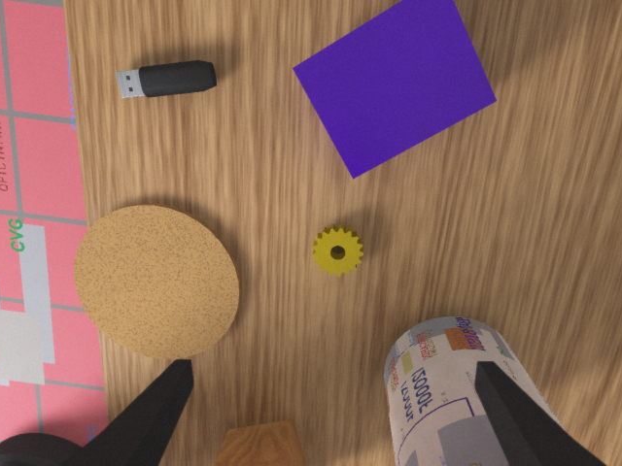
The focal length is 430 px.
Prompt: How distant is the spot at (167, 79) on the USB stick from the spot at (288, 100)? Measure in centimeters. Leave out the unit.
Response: 5.7

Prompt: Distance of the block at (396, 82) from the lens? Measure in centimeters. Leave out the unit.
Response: 17.1

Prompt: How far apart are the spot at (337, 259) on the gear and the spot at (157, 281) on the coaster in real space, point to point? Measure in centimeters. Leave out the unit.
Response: 10.2

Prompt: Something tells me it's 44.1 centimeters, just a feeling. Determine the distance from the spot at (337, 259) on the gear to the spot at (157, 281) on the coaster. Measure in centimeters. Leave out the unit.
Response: 10.2

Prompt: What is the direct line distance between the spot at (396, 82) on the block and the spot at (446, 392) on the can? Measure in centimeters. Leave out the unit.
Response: 13.1

